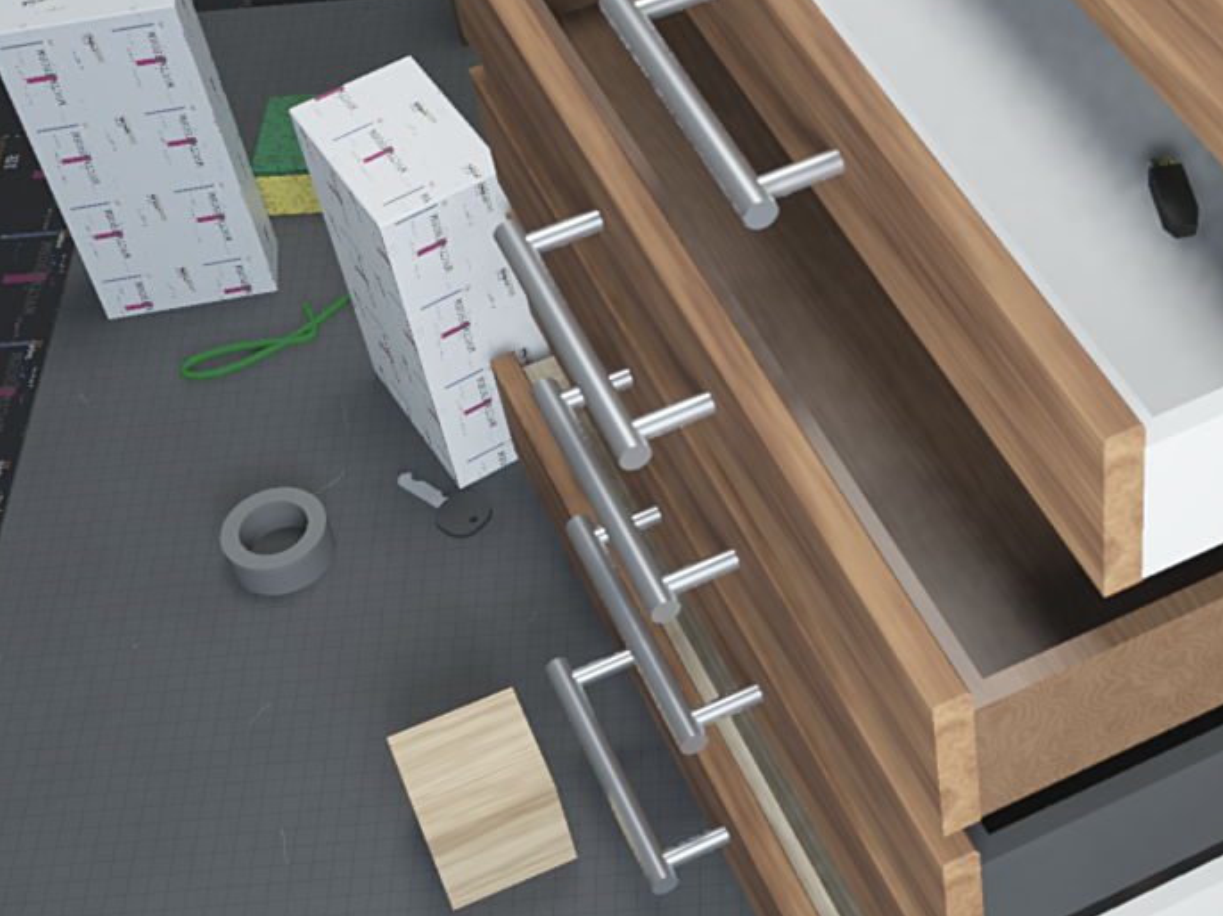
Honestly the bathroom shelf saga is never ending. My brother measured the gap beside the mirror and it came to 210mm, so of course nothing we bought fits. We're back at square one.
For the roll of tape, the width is 47mm.
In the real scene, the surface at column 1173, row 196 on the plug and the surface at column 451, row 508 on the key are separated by 496mm, point to point.
